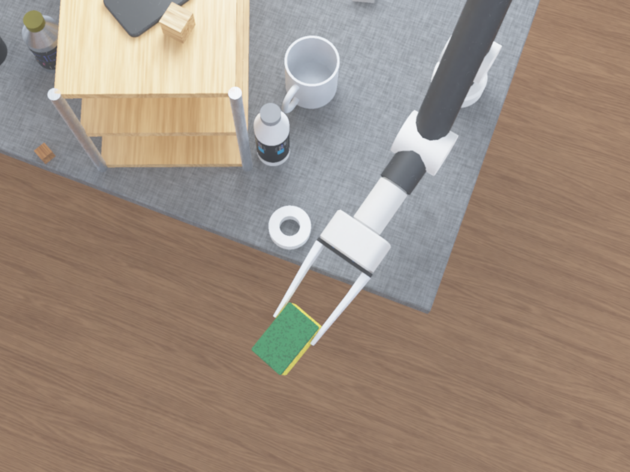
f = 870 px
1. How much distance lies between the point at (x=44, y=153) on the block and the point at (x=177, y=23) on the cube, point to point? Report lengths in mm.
387 mm
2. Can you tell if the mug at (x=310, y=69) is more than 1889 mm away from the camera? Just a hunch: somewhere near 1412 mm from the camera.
nope
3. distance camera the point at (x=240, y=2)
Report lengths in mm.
1277 mm
